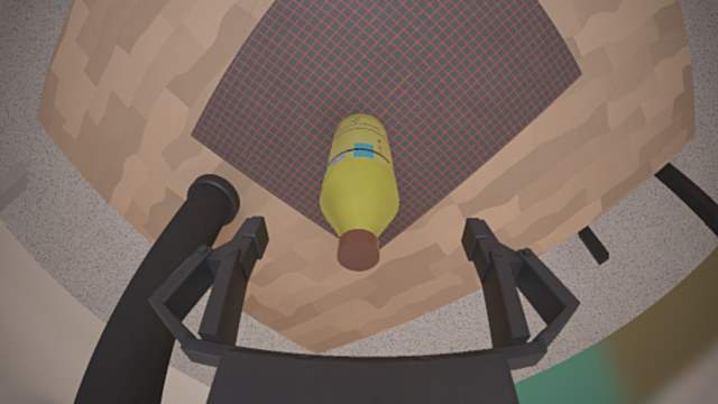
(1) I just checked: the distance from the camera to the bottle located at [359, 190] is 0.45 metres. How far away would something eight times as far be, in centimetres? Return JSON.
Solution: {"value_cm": 360}
